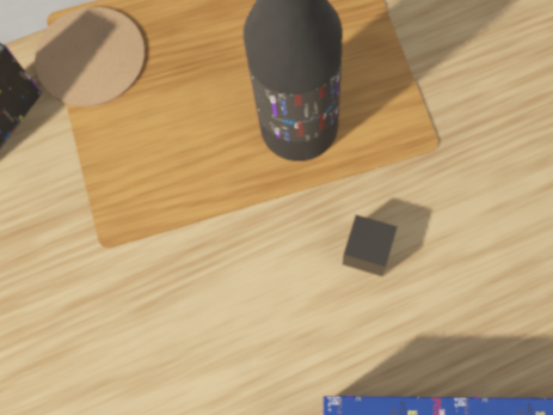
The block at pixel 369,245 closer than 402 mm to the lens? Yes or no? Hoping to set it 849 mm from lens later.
no
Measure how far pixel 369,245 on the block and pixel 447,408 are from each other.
It's about 125 mm.
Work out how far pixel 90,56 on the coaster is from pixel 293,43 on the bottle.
Estimated: 242 mm.
